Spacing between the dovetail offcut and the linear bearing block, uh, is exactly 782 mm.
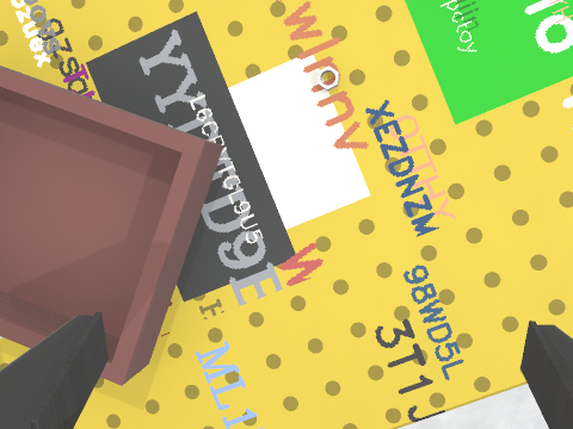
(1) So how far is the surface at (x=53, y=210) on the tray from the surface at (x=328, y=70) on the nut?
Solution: 154 mm
